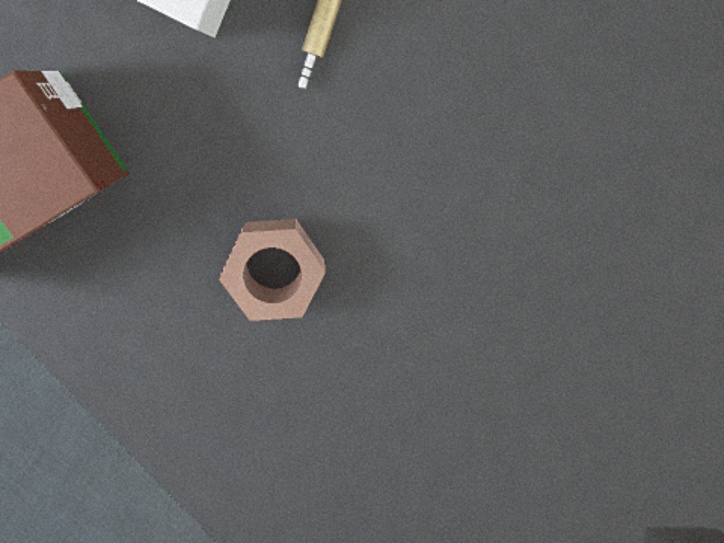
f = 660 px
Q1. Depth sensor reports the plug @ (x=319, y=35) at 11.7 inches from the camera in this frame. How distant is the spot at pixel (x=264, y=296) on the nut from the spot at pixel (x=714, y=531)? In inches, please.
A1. 9.7 inches

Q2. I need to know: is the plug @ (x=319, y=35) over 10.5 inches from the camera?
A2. yes

